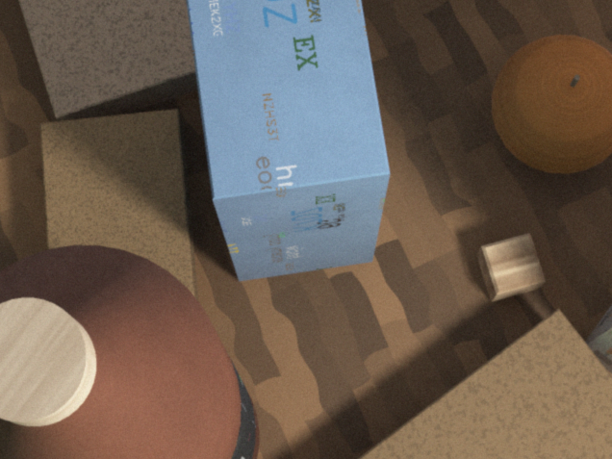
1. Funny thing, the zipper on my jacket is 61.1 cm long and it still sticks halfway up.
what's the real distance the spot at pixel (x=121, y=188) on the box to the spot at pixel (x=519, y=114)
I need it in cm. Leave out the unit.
18.4
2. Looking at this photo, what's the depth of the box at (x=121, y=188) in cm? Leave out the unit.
63.9
